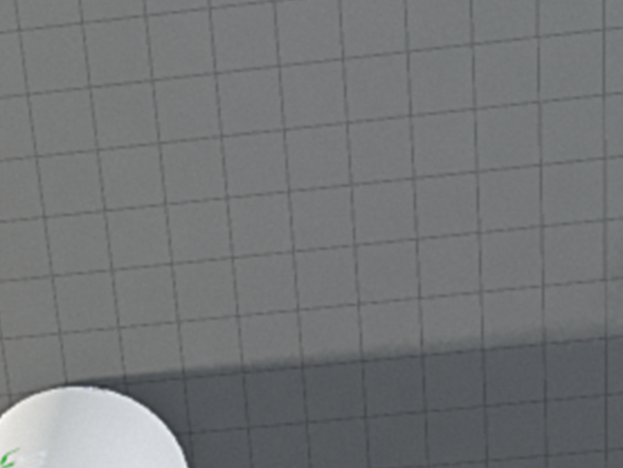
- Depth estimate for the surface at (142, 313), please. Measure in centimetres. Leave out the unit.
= 30.5
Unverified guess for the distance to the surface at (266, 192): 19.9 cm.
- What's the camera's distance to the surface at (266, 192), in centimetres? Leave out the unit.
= 30.2
